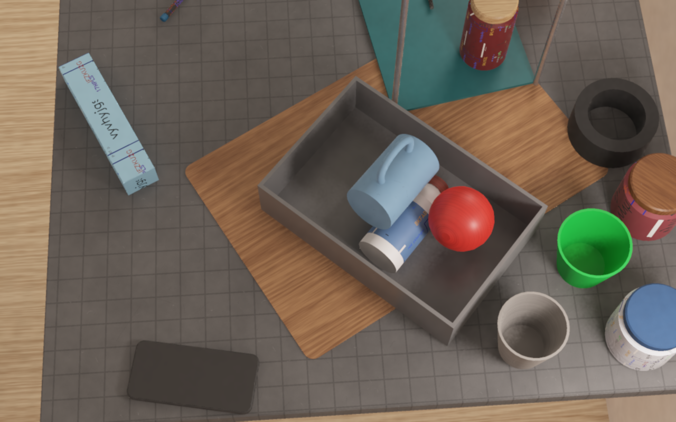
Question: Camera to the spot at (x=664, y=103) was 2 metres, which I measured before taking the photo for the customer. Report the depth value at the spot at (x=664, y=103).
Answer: 2 metres

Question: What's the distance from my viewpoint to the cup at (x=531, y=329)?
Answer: 1.5 metres

